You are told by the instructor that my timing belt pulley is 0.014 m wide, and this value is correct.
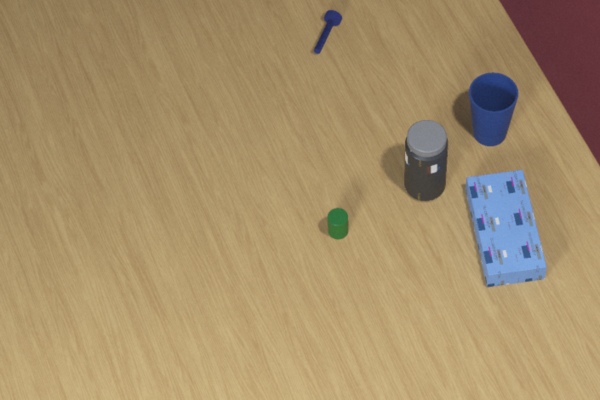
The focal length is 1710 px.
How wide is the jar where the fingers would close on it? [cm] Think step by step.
Distance from the camera ≈ 256.3 cm
Opposite edges: (405, 159), (446, 161)
Size in the image = √((446 − 405)² + (161 − 159)²) = 41 px
True size = distance from the camera × size in the image ÷ focal length = 256.3 × 41 ÷ 1710 = 6.1 cm
